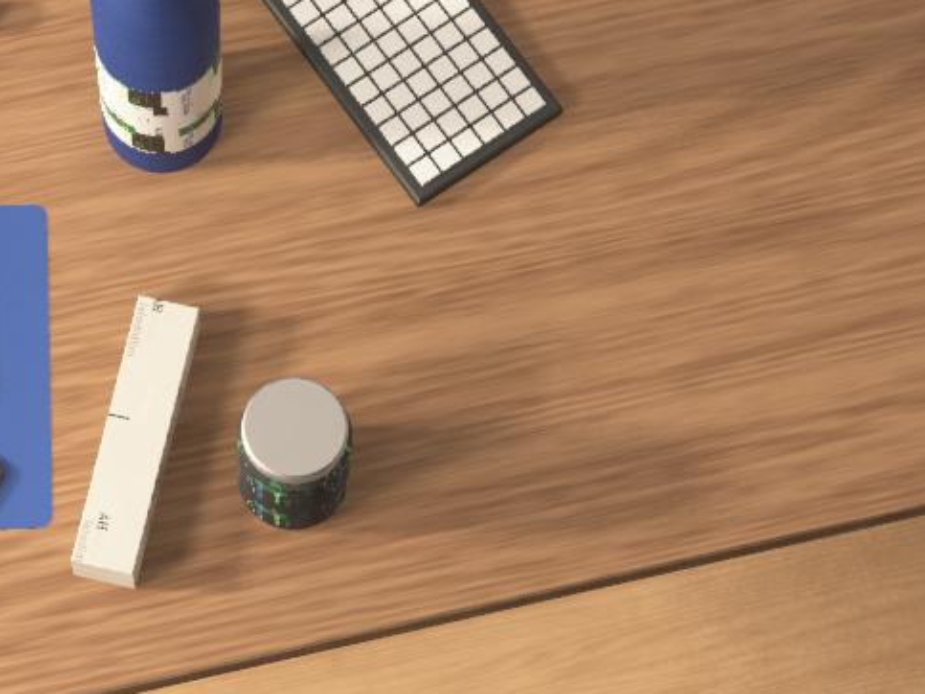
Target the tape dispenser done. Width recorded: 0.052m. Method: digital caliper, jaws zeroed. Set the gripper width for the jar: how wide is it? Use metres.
I'd put it at 0.08m.
